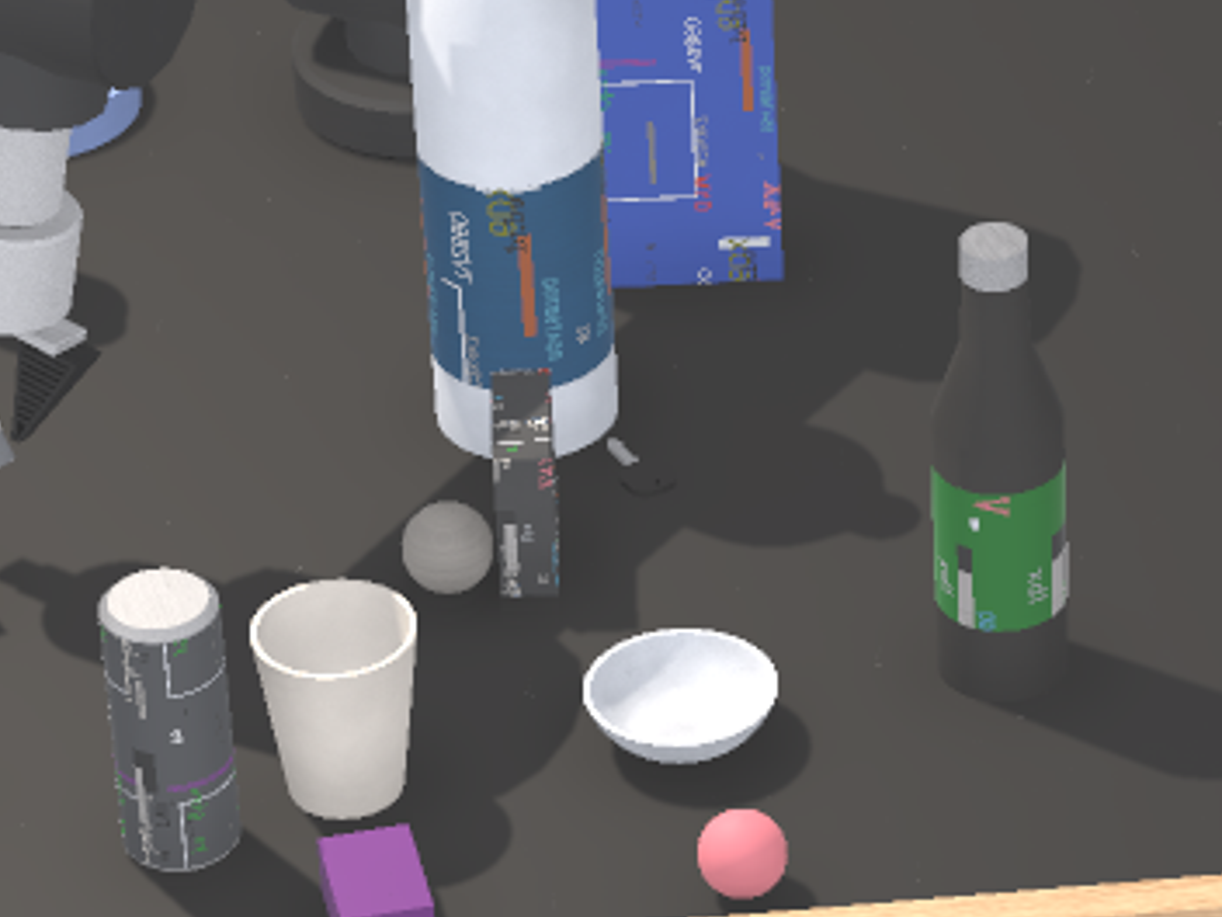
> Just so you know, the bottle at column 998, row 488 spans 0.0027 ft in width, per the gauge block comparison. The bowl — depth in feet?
11.2 ft
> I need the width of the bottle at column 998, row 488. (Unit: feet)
It looks closer to 0.2 ft, so I'd double-check that 0.0027 ft.
